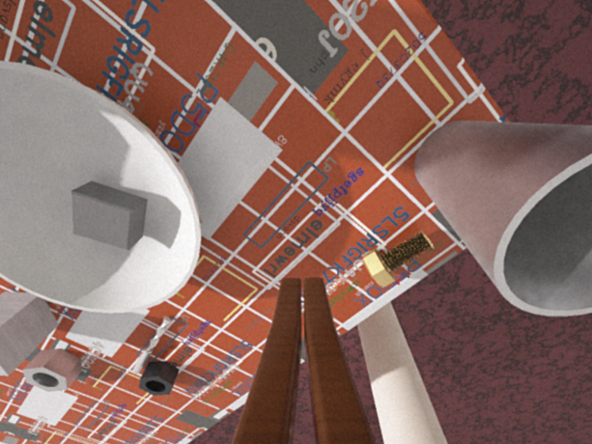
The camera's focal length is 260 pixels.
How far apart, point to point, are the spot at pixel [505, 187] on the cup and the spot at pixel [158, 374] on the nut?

Estimated: 31.6 centimeters.

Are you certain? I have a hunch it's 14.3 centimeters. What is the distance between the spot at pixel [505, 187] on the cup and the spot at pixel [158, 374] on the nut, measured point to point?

Estimated: 31.6 centimeters.

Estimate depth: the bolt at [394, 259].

18.5 centimeters.

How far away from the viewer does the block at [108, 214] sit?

Somewhere near 16.6 centimeters.

